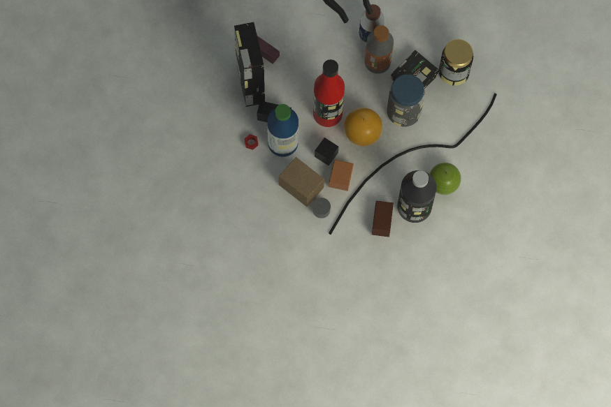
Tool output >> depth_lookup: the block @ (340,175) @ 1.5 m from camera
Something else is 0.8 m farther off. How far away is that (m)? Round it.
2.3 m

